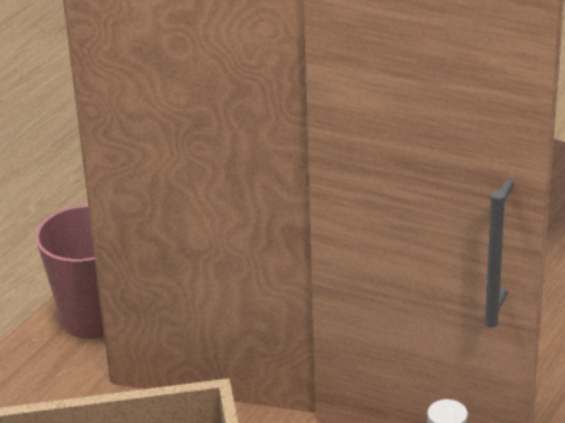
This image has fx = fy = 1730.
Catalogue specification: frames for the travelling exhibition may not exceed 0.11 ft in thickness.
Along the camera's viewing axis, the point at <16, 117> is 12 ft out.
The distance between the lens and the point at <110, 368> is 5 ft.
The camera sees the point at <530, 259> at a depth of 5 ft.
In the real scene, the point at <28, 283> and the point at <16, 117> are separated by 2 ft, point to point.
